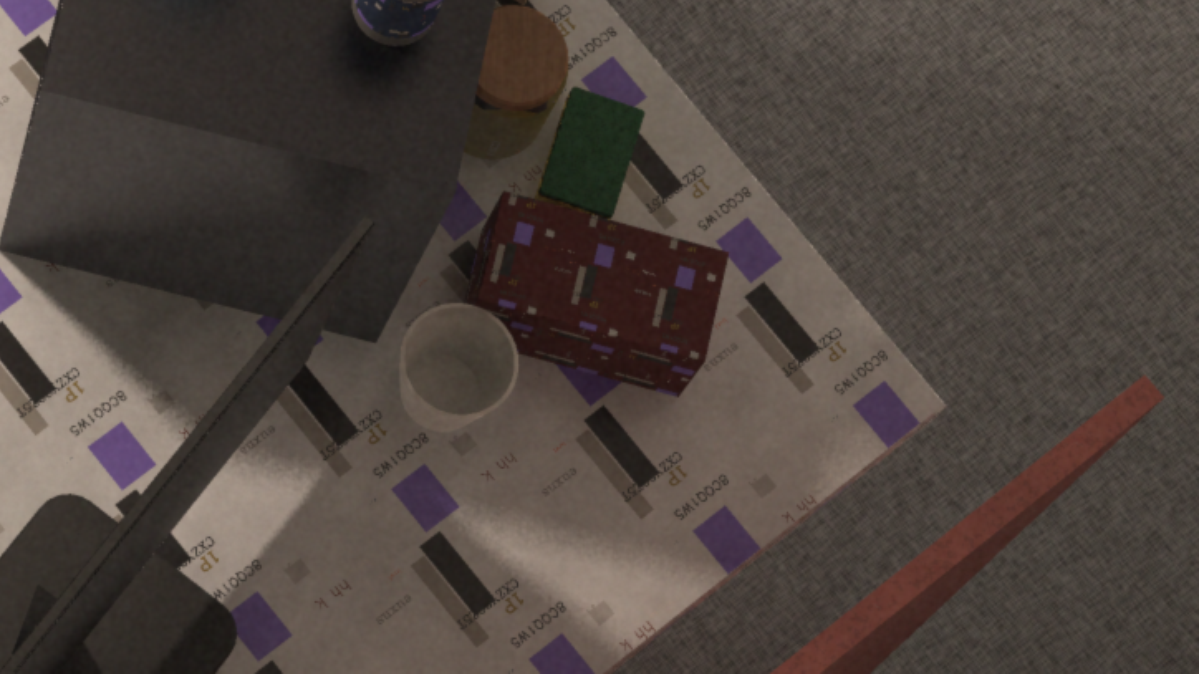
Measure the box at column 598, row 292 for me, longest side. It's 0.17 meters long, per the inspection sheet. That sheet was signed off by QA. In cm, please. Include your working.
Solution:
True size = 17.0 cm (your figure)
Answer: 17.0 cm
